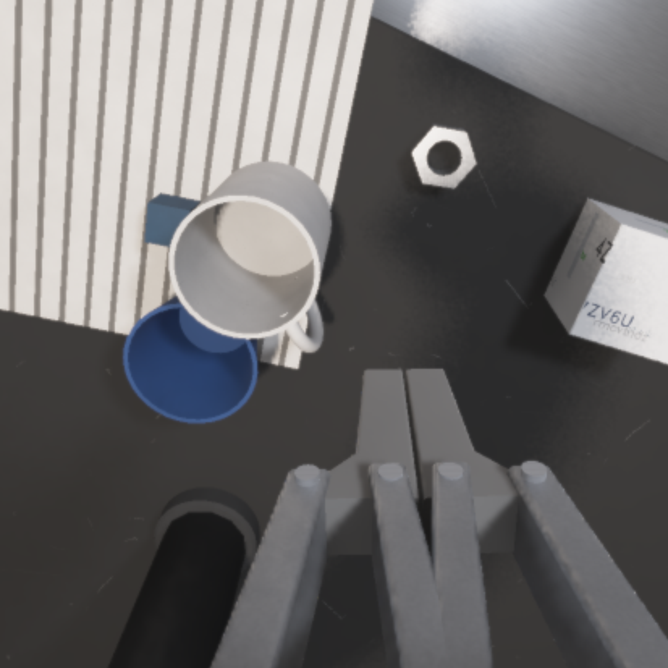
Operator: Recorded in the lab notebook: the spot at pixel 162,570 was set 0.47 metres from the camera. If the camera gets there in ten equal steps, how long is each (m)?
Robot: 0.047
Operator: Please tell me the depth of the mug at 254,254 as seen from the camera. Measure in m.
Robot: 0.445
